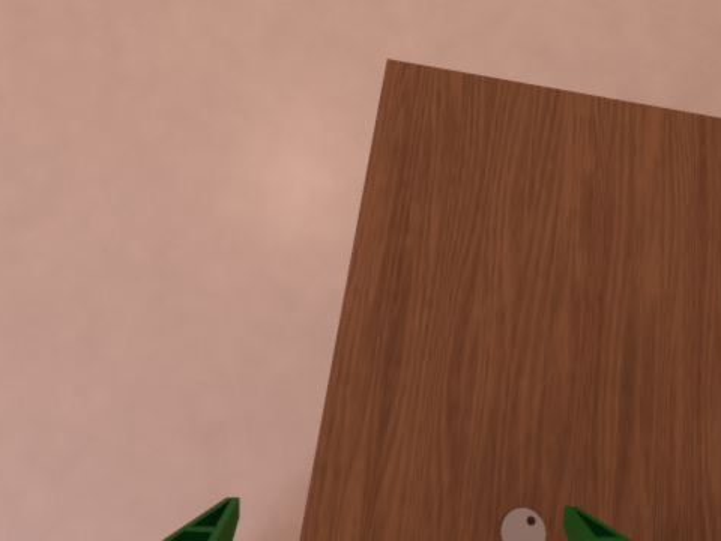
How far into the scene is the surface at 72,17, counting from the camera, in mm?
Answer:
~1209 mm
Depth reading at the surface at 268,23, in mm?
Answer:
~1221 mm
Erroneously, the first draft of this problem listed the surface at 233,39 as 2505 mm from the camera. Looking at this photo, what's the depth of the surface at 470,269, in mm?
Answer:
~295 mm
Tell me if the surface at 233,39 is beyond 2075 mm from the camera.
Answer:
No
